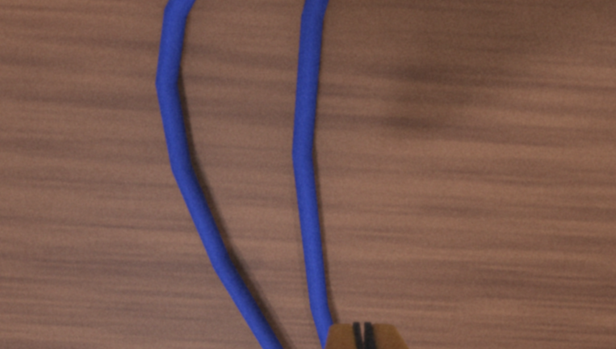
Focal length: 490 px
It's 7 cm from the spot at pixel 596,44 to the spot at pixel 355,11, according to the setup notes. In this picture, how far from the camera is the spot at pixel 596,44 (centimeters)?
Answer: approx. 14.1 cm
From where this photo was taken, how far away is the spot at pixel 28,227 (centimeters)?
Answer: approx. 16 cm
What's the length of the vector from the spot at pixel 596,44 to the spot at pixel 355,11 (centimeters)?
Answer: 7 cm
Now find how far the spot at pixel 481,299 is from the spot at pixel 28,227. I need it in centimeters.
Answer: approx. 15.5 cm
